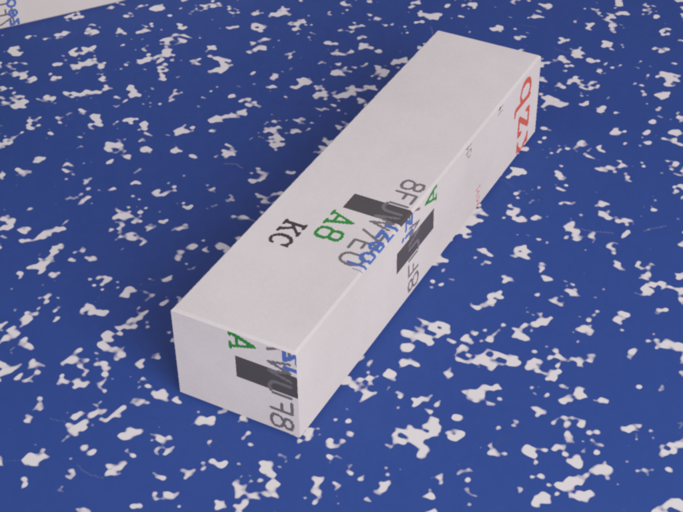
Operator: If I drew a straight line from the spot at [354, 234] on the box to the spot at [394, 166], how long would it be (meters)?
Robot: 0.039
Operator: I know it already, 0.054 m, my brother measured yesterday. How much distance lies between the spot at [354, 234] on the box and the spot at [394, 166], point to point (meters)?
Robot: 0.054
